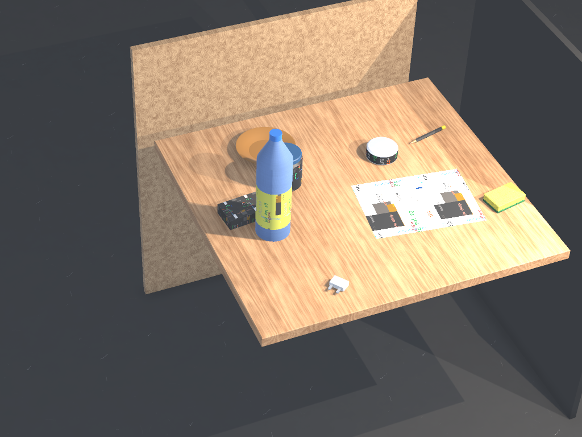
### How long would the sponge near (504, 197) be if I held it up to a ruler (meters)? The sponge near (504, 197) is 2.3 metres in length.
About 0.1 metres, going by the photo. Is 2.3 metres a typo?

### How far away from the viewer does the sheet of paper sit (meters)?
~3.51 metres

